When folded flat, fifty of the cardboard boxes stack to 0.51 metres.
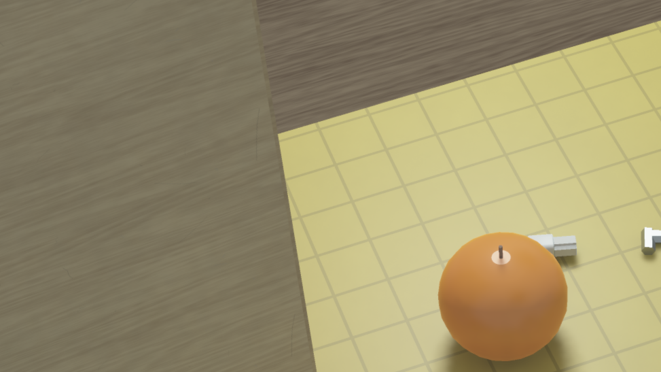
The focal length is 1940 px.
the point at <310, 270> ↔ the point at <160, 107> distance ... 0.37 metres
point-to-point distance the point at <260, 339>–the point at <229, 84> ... 0.2 metres
